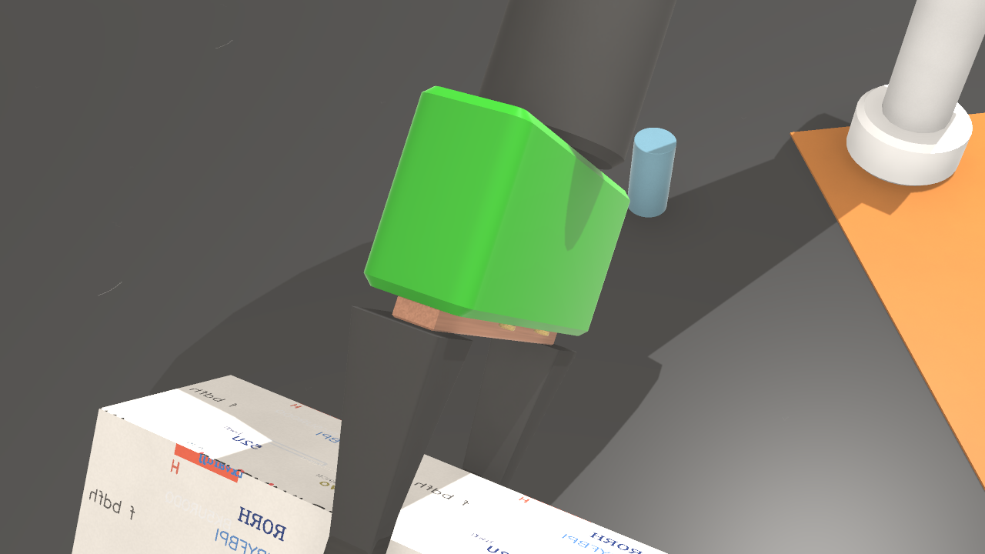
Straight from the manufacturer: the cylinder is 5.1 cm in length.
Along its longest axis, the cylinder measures 5.1 cm.
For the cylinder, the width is 2.2 cm.
